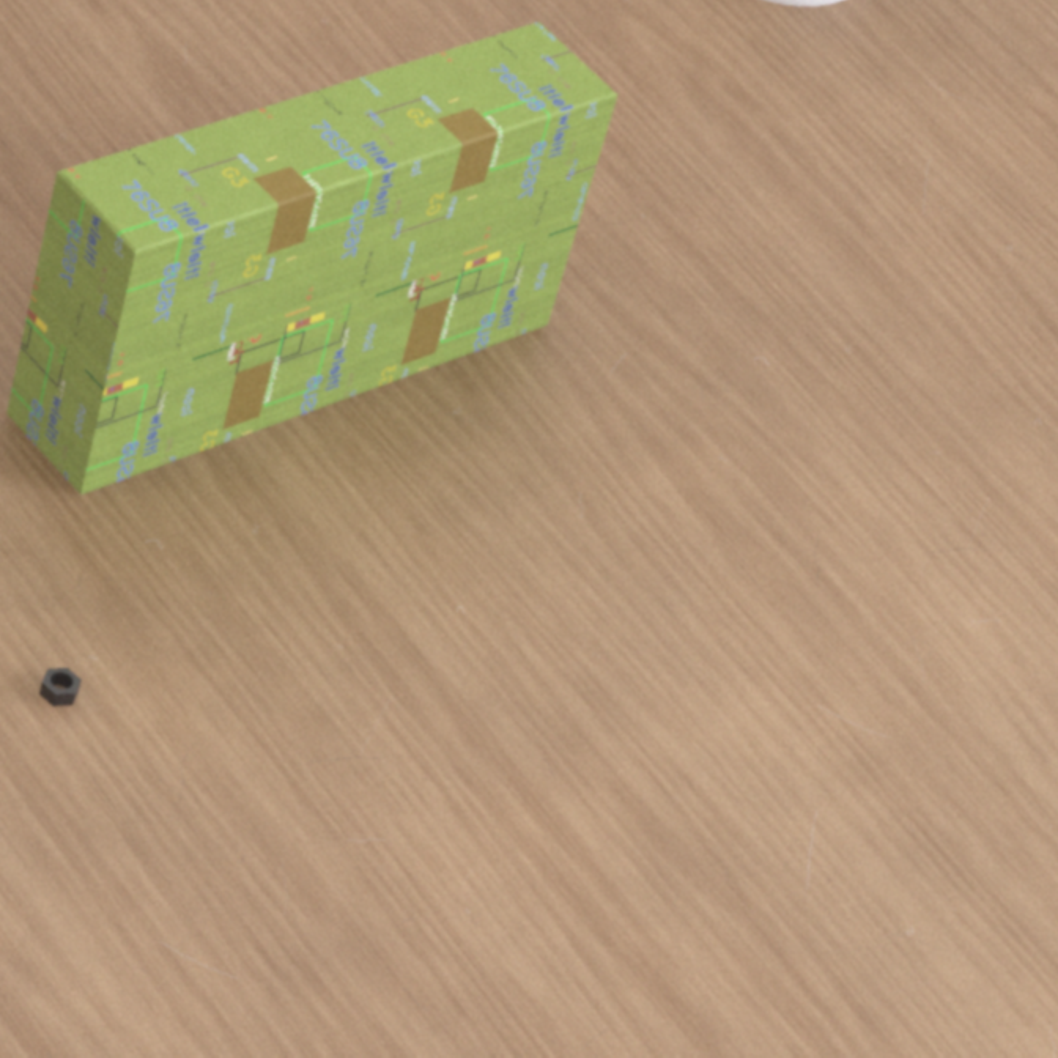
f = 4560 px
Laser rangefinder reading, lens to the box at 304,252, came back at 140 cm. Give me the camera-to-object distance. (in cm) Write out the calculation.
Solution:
Distance = 140.0 cm, as given
So the depth is 140.0 cm.
